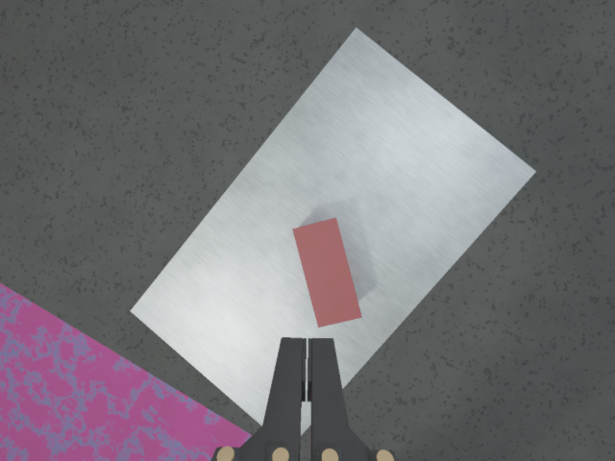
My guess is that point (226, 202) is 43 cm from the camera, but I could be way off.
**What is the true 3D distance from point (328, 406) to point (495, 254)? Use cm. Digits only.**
30.3

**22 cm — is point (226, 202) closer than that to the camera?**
no

